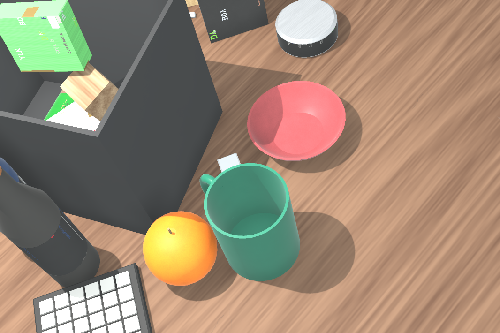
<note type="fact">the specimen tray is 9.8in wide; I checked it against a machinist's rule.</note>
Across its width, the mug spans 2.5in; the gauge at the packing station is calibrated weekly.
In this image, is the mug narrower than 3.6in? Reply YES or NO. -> YES
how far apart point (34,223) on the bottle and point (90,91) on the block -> 5.2in
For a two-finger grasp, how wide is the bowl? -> 3.6in
